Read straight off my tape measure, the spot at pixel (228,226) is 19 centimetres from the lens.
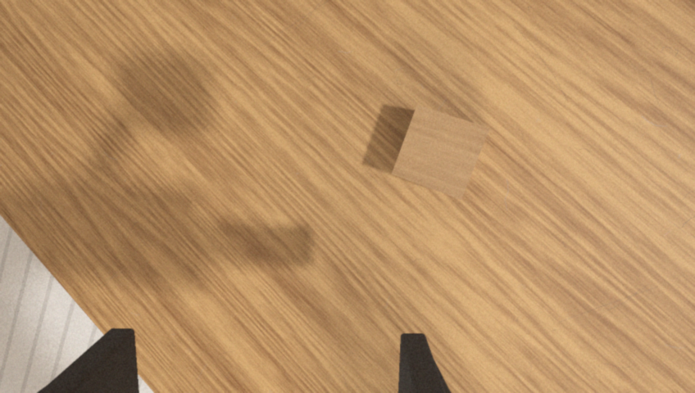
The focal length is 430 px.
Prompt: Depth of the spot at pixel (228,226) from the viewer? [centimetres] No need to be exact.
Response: 19 centimetres

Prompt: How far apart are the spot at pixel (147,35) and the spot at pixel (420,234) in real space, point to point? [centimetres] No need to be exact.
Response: 15 centimetres

